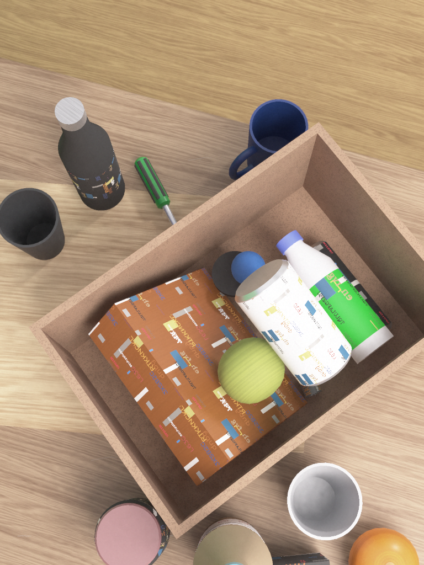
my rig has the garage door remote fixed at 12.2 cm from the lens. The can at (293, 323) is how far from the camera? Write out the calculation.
Actual size ≈ 6.4 cm
Endpoints: (268, 343), (319, 304)
Apparent size = √((319 - 268)² + (343 - 304)²) = 64 px
Focal length ≈ 820 px
Distance = focal length × actual size / apparent size = 820 × 6.4 / 64 = 82.0 cm
